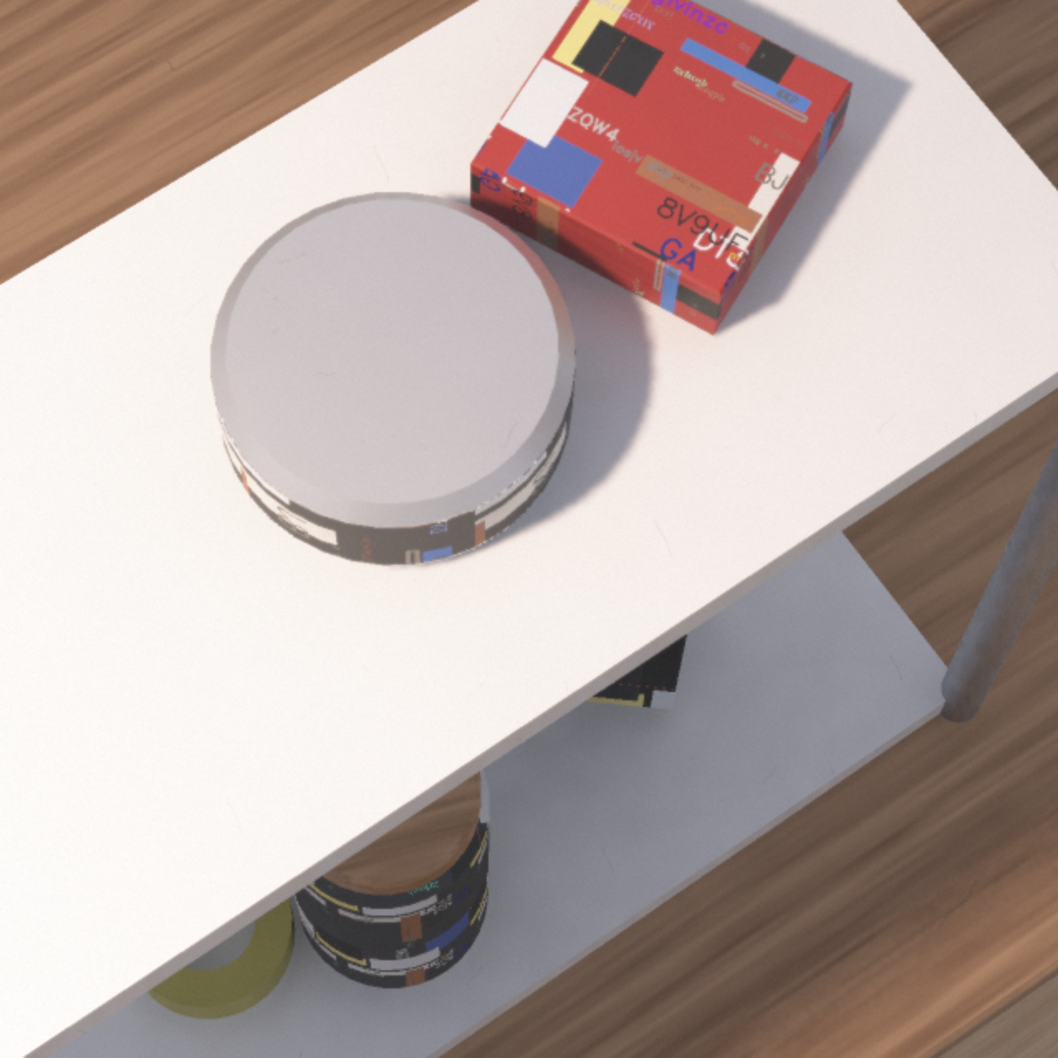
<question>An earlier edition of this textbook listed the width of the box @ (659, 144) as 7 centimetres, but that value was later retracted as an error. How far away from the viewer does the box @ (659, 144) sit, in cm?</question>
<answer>73</answer>
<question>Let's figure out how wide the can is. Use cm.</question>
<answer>8.4</answer>
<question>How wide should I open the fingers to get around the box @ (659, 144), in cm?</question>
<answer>7.1</answer>
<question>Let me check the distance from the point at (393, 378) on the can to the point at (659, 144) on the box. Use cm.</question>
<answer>9.2</answer>
